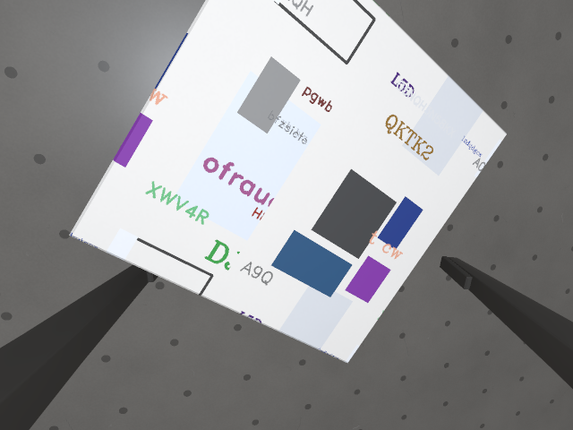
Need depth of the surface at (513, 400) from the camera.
19.1 centimeters, roughly.
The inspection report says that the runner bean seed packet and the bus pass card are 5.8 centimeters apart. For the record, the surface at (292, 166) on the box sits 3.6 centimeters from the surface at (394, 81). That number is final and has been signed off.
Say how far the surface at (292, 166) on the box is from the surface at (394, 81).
It comes to 3.6 centimeters.
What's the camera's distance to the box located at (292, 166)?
That's 7.5 centimeters.
